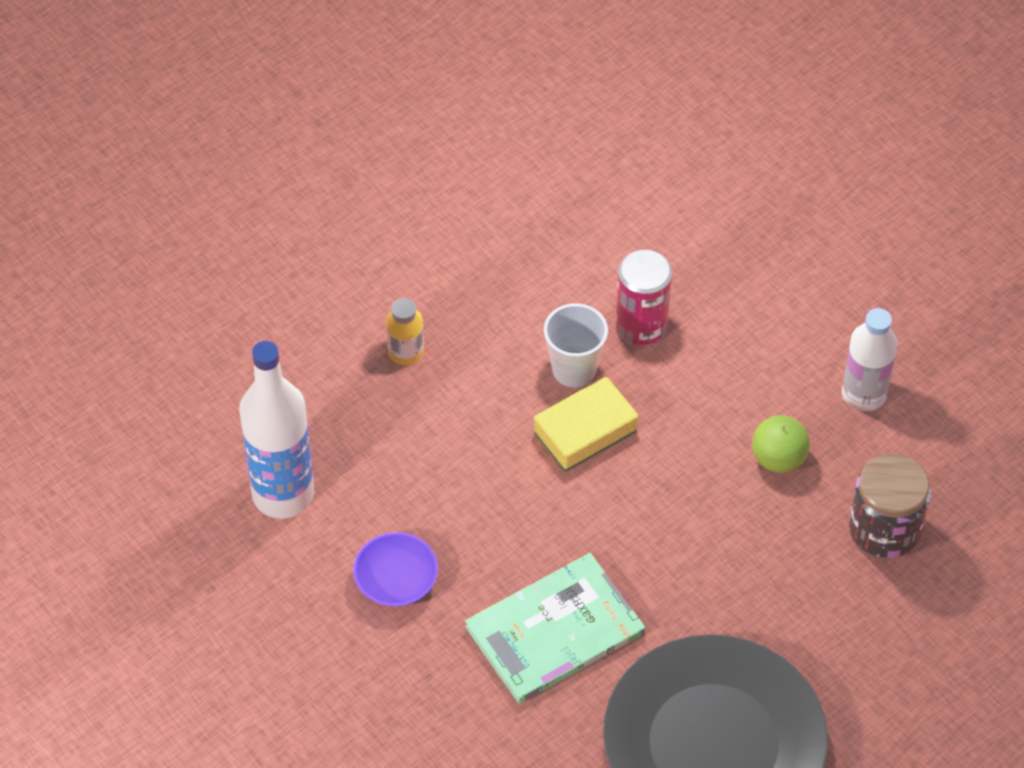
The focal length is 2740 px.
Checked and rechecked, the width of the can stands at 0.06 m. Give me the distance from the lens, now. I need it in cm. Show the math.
Physical span = 6.0 cm (given)
Opposite edges: (617, 296), (669, 299)
Span in pixels = sqrt((669 - 617)^2 + (299 - 296)^2) = 52 px
Distance = focal length * physical span / span in pixels = 2740 * 6.0 / 52 = 316.2 cm
